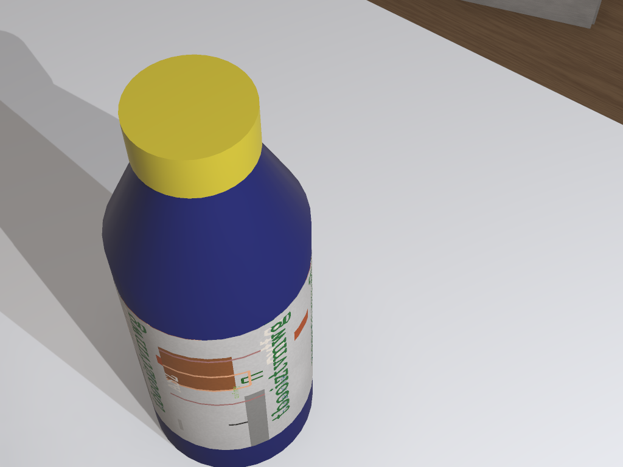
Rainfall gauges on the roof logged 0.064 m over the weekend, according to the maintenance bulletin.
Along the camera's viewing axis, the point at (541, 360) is 0.334 m out.
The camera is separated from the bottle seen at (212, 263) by 0.227 m.
